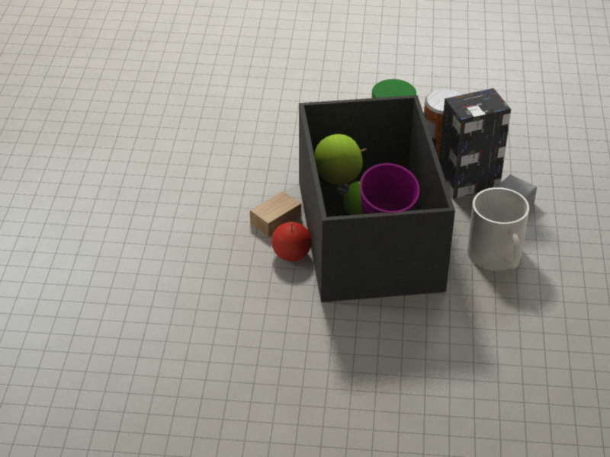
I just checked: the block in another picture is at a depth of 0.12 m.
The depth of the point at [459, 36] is 2.51 m.
